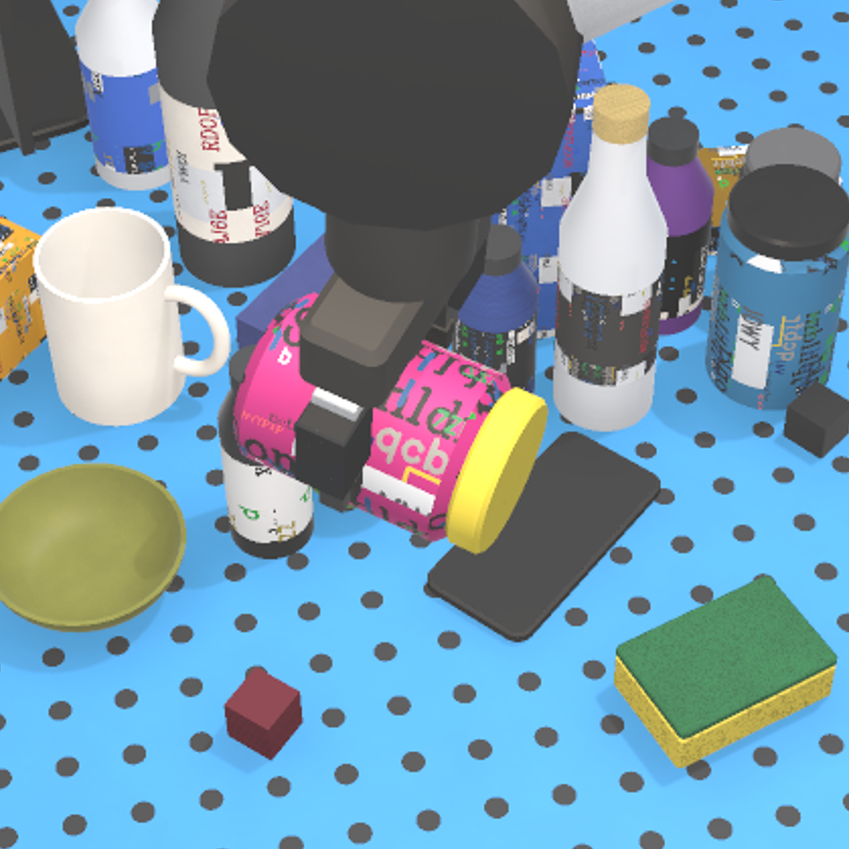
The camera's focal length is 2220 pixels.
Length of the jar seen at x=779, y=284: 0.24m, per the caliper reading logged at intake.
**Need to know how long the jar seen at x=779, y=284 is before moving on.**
0.24m

